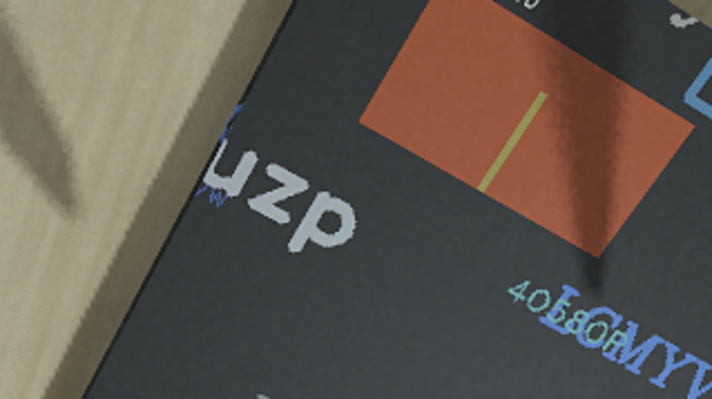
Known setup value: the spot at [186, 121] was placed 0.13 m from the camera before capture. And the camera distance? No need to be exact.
0.13 m.
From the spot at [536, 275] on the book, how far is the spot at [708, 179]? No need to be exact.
0.04 m.
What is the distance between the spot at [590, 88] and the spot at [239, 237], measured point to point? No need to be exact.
0.07 m.
